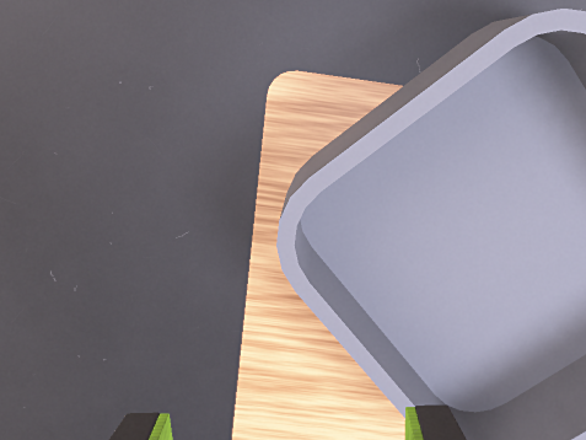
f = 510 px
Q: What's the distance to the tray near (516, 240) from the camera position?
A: 26.5 cm.
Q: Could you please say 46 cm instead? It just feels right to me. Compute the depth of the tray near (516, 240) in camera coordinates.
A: 26.5 cm.
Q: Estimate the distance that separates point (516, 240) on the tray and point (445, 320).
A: 5.9 cm.
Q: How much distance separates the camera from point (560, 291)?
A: 27.3 cm.
